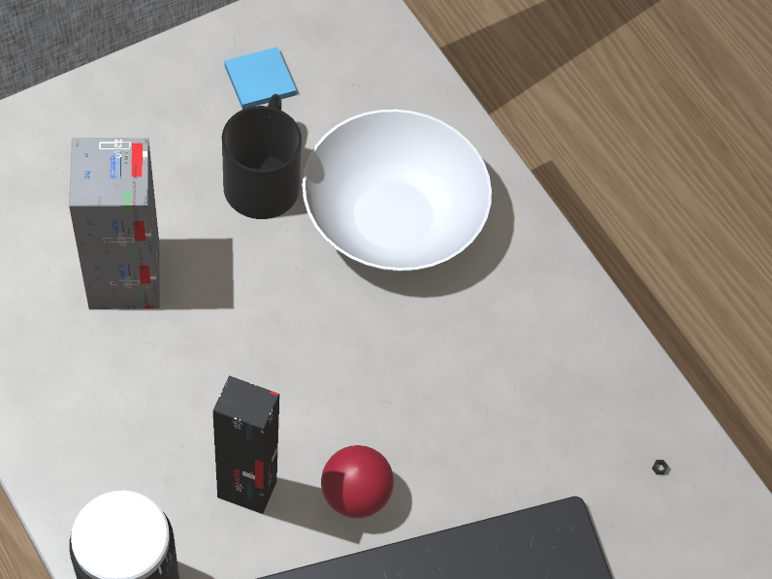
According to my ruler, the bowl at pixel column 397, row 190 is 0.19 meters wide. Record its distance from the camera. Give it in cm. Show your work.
Physical span = 19.0 cm (given)
Opposite edges: (303, 190), (491, 190)
Apparent span = 491 - 303 = 188 px
Focal length ~ 1610 px
Distance = focal length * physical span / apparent span = 1610 * 19.0 / 188 = 162.7 cm
